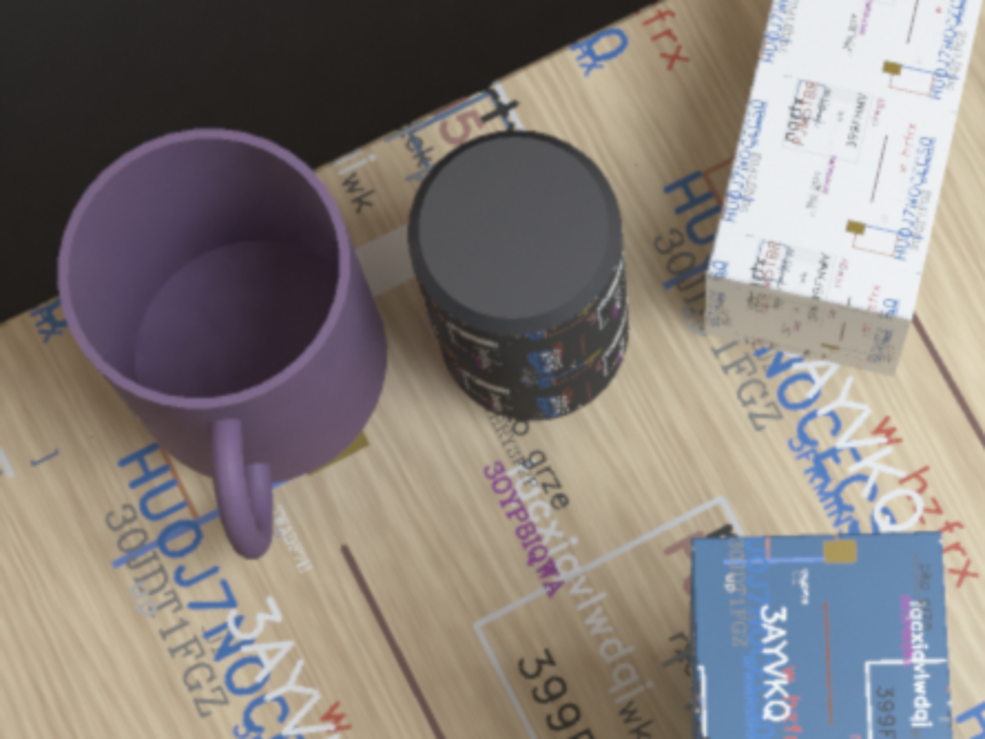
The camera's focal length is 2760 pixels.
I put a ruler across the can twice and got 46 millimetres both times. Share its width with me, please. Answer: 46 millimetres
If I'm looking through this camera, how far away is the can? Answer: 622 millimetres
